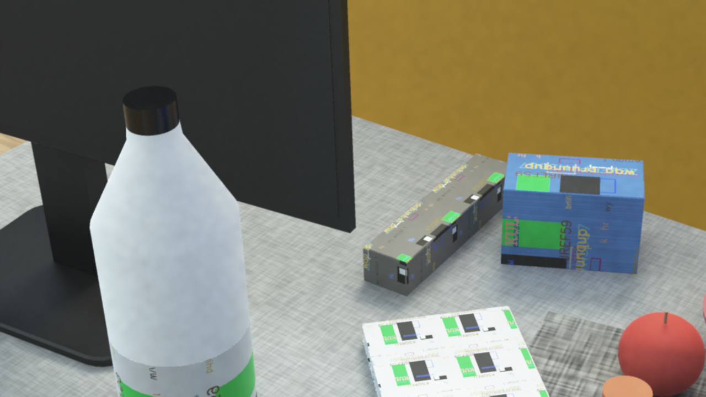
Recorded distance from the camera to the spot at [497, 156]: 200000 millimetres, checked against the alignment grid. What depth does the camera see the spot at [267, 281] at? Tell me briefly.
1084 millimetres, roughly.

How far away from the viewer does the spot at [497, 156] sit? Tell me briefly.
That 200000 millimetres doesn't fit this picture. I'd estimate 1586 millimetres.

